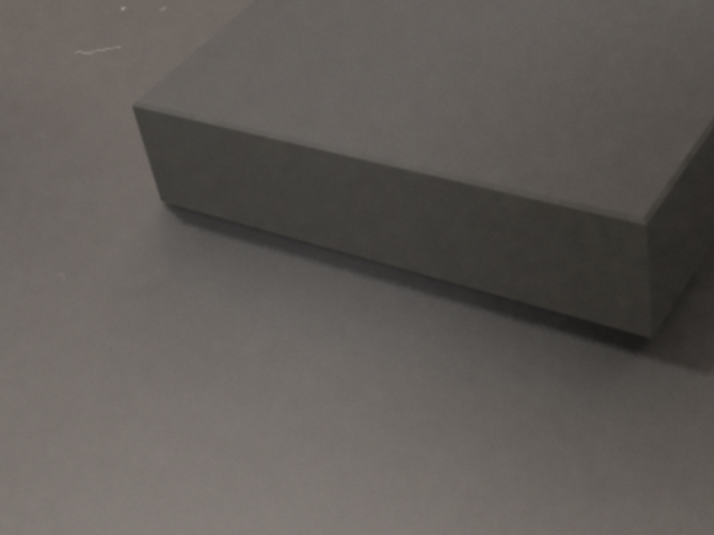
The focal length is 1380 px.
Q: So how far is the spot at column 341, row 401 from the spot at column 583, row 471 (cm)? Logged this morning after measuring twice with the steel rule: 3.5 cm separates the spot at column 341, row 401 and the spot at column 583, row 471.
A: 3.5 cm
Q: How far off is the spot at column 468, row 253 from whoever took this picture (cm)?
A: about 20 cm
